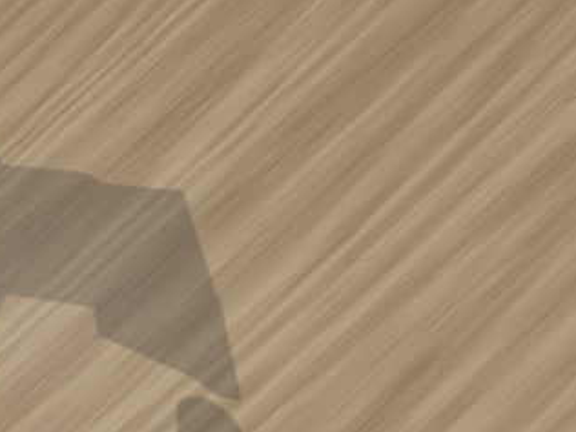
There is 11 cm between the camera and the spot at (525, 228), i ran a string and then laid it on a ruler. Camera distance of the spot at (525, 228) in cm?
The depth is 11 cm.
